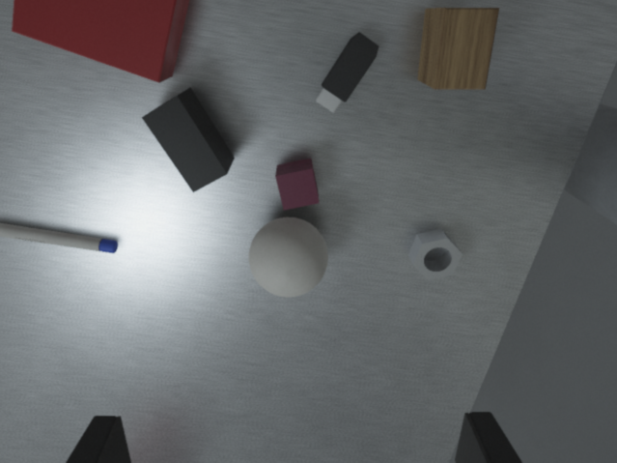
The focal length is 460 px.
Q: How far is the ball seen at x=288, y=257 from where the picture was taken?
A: approximately 0.297 metres
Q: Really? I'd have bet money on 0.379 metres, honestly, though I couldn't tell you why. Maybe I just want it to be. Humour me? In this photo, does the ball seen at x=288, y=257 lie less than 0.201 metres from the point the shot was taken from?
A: nope
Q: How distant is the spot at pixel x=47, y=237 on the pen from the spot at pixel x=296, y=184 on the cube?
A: approximately 0.193 metres
